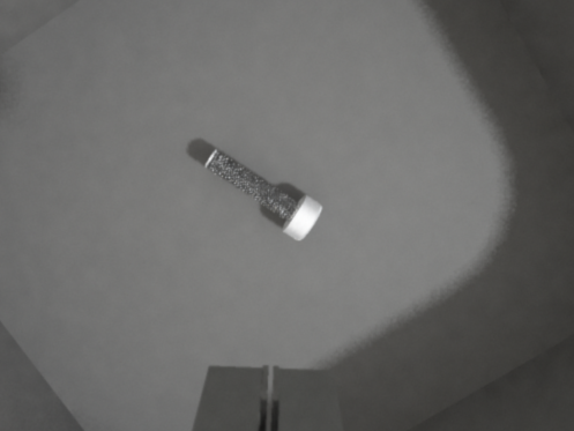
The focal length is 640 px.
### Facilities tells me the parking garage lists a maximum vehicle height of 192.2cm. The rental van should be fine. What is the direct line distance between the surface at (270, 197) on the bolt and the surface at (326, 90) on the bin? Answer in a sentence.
Between the surface at (270, 197) on the bolt and the surface at (326, 90) on the bin, the distance is 5.2cm.

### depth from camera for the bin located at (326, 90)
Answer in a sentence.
Measured from the camera, the bin located at (326, 90) is 27.8cm away.

